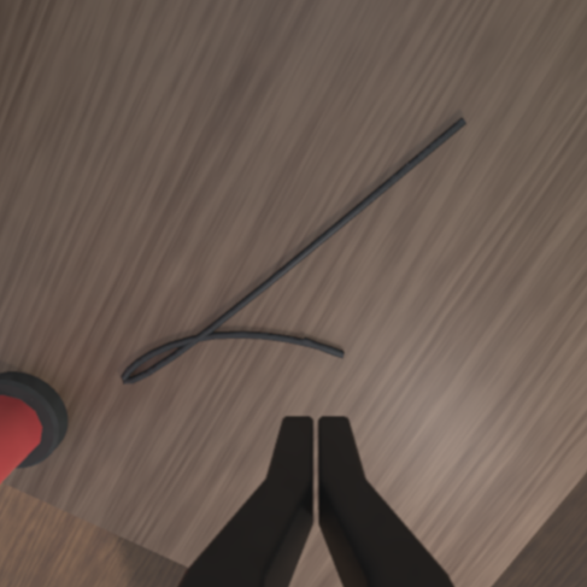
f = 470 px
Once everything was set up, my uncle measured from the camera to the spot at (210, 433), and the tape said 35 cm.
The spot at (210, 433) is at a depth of 35 cm.
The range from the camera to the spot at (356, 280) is 31.6 cm.
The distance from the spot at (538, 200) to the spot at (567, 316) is 8.3 cm.
